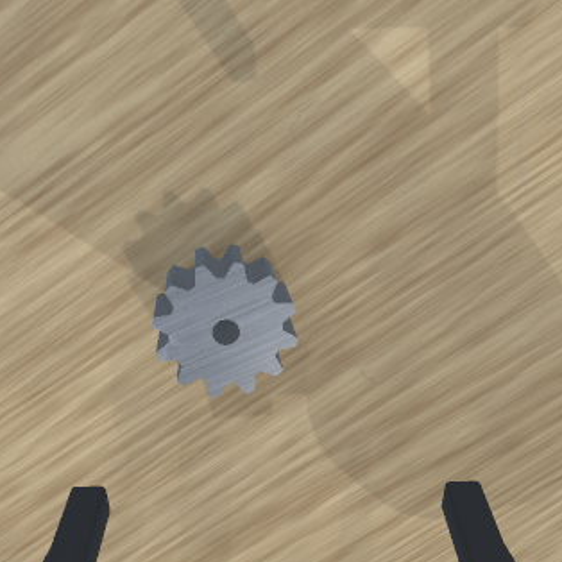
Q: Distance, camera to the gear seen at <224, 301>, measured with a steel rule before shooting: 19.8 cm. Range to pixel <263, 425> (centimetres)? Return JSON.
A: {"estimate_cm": 24.1}
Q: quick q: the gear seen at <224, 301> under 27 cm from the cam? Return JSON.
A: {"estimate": true}
